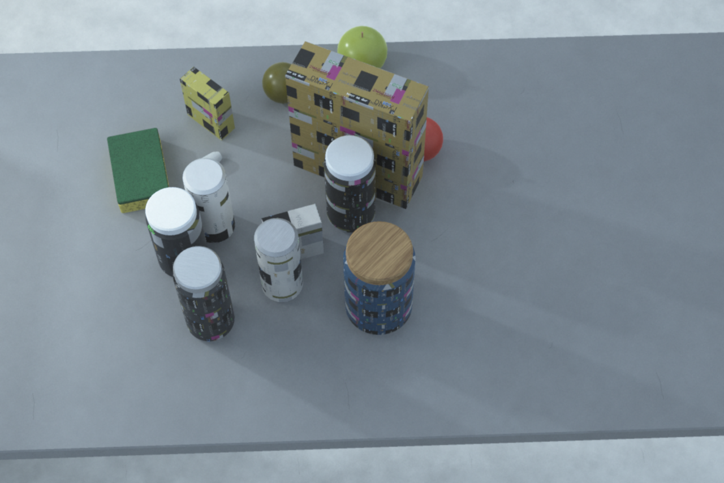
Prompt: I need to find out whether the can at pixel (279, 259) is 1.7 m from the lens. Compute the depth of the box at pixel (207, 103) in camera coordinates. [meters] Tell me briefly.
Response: The box at pixel (207, 103) sits 1.7 m from the camera.

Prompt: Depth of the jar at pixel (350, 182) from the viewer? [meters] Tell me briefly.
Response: Relative to the camera, the jar at pixel (350, 182) sits at a depth of 1.6 m.

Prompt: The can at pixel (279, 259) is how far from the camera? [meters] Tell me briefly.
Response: The depth of the can at pixel (279, 259) is 1.6 m.

